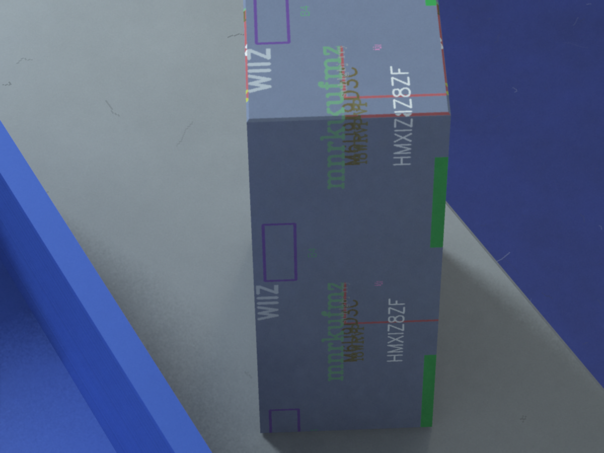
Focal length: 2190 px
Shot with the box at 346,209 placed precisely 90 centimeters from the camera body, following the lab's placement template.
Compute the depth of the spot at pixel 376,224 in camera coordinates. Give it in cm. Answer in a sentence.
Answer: The depth at the spot at pixel 376,224 is 90.8 centimeters.
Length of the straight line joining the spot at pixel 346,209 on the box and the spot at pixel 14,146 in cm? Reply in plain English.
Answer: Straight-line distance, the spot at pixel 346,209 on the box to the spot at pixel 14,146: 19 centimeters.
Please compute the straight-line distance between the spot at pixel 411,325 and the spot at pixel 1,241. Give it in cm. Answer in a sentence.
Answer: Measured in 3D, the distance from the spot at pixel 411,325 to the spot at pixel 1,241 is 22.1 centimeters.
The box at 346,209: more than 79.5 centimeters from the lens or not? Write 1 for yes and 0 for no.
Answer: 1
